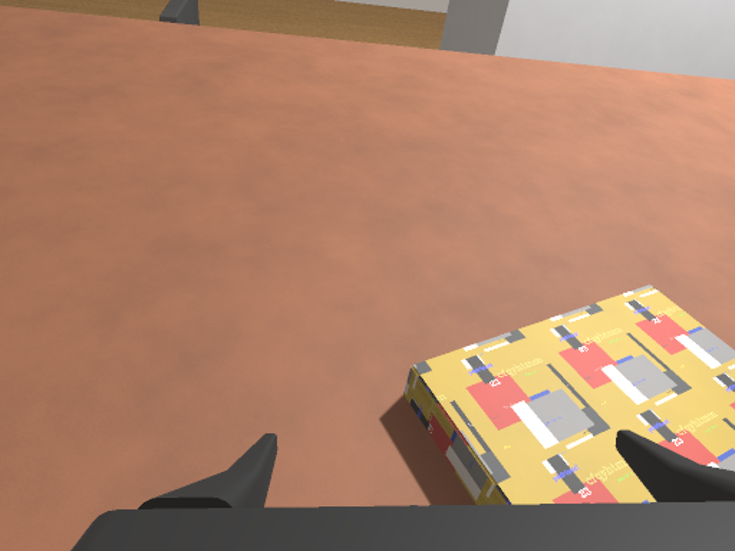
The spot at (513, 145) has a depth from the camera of 49 cm.
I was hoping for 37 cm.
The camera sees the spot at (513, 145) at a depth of 49 cm.
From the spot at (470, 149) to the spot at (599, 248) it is 15 cm.
